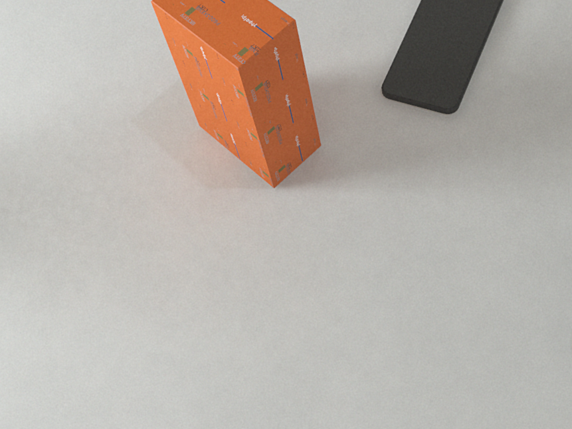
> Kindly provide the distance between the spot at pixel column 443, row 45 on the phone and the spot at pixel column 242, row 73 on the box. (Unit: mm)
272mm
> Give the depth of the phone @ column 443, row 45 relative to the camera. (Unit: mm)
956mm
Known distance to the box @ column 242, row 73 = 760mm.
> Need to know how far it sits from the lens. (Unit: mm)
760mm
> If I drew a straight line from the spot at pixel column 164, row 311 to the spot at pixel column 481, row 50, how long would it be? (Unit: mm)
388mm
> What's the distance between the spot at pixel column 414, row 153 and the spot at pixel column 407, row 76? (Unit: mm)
81mm
